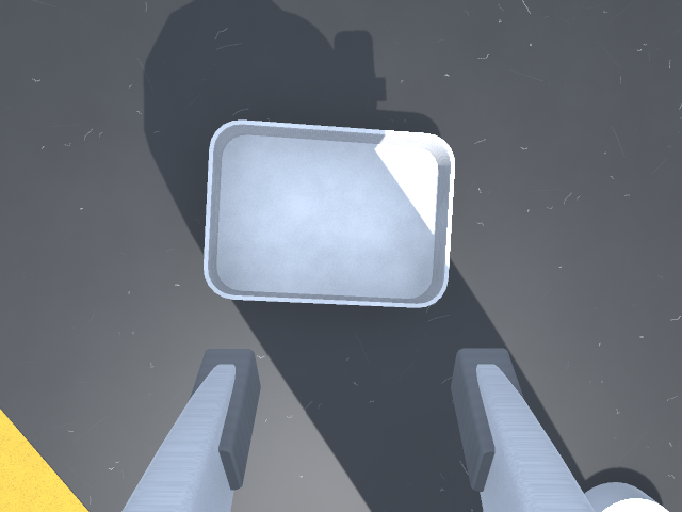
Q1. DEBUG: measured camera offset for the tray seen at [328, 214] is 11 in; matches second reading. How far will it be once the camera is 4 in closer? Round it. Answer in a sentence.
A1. It works out to 7 in.

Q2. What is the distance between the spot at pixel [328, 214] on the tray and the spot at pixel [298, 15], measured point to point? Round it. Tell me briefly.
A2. Straight line: 5 in.

